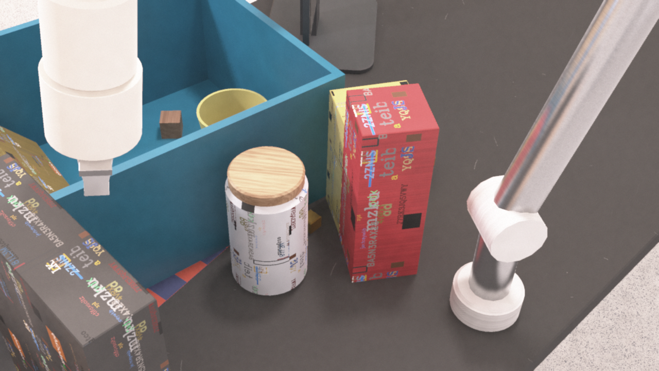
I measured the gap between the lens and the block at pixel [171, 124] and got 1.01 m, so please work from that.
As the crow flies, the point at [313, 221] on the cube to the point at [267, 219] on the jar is 0.15 m.
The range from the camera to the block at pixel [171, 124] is 1.01 m.
